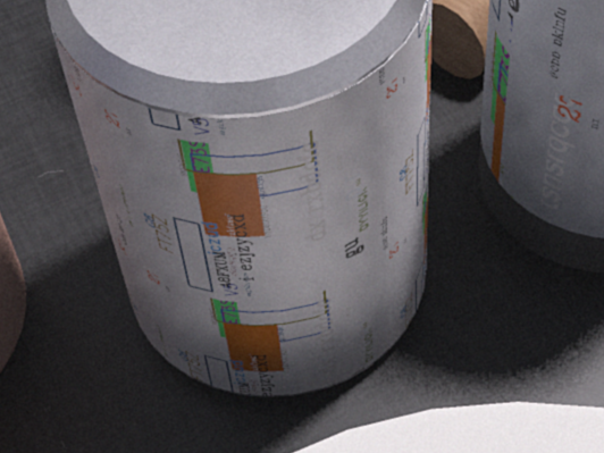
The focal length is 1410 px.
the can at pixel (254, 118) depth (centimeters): 25
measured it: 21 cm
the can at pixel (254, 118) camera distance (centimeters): 21
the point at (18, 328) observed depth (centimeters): 29
